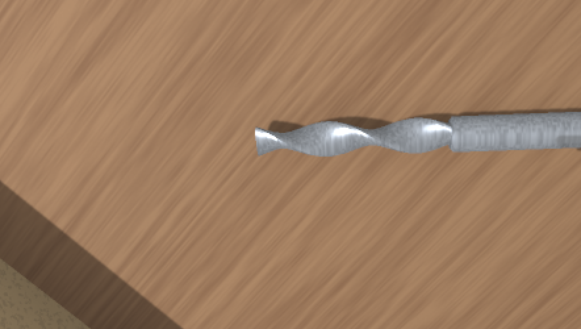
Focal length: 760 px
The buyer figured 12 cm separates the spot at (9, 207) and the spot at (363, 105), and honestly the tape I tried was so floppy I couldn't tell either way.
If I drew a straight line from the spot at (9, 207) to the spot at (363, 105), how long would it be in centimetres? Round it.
11 cm
